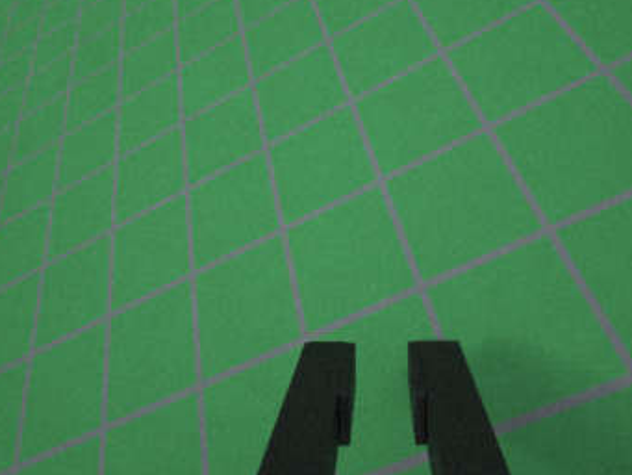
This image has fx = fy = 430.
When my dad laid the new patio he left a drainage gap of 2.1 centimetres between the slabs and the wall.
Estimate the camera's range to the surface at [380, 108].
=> 15.5 centimetres
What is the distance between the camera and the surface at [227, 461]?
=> 14 centimetres
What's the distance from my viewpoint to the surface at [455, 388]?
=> 8.2 centimetres
